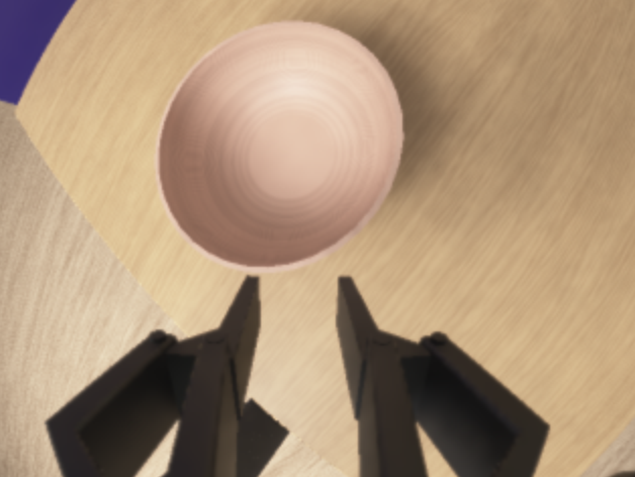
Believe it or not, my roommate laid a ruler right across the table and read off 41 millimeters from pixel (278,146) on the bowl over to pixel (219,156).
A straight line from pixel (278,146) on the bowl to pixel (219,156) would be 41 millimeters long.
